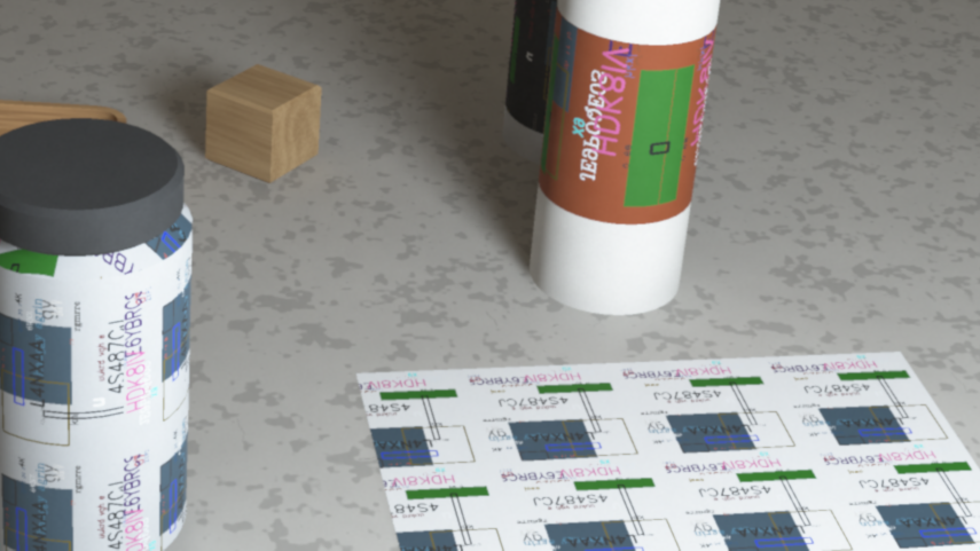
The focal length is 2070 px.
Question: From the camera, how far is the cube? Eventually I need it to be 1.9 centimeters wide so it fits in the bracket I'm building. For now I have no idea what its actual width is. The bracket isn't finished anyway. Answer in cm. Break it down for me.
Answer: Physical span ≈ 4.8 cm
Opposite edges: (206, 120), (318, 126)
Span in the image = √((318 − 206)² + (126 − 120)²) = 112 px
Distance from the camera = focal length × physical span ÷ span in the image = 2070 × 4.8 ÷ 112 = 88.7 cm
